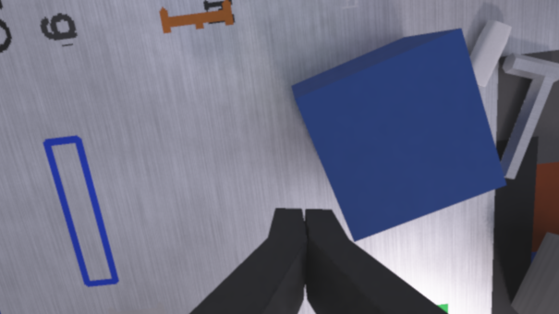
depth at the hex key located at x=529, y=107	16.1 cm
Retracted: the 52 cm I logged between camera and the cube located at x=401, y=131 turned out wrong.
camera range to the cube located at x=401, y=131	11.7 cm
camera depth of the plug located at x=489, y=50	15.4 cm
